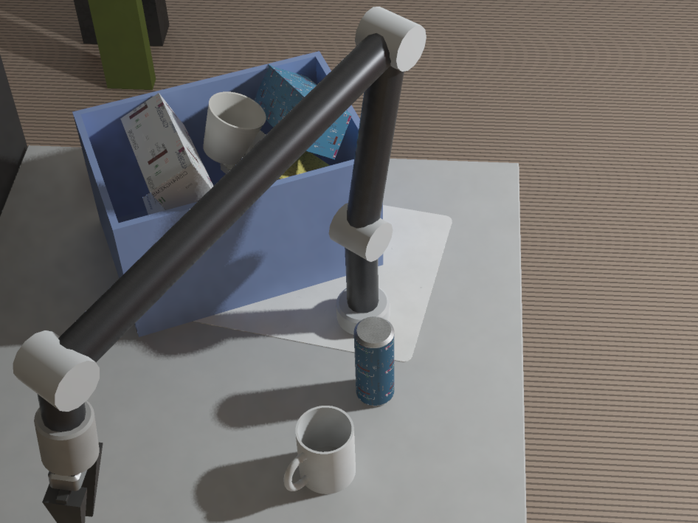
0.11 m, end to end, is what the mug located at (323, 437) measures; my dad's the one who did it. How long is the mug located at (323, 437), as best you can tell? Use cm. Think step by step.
Actual span = 11.0 cm, as given
Answer: 11.0 cm
